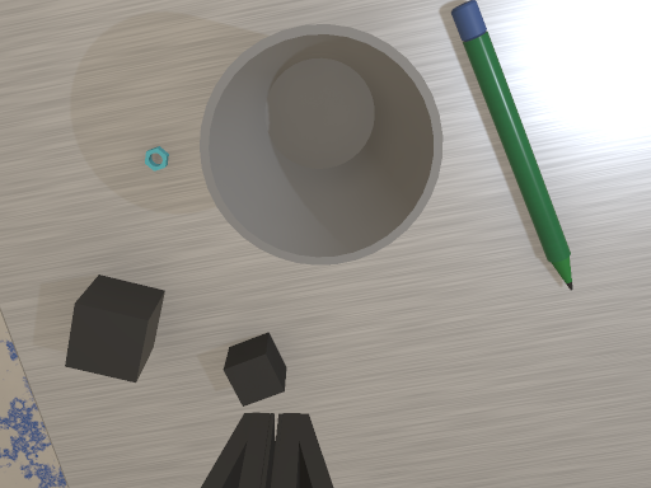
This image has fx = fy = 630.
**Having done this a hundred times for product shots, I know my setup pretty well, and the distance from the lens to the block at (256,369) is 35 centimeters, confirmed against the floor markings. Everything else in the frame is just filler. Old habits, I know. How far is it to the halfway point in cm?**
17.5cm

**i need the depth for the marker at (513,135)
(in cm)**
32.1cm

